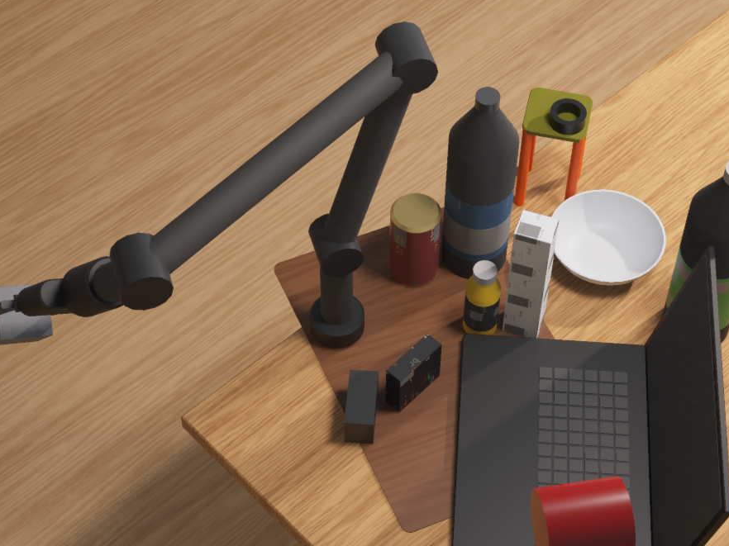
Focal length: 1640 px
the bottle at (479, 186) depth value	203 cm
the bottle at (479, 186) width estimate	9 cm
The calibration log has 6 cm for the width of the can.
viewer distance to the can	196 cm
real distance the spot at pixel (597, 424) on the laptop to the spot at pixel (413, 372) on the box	22 cm
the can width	6 cm
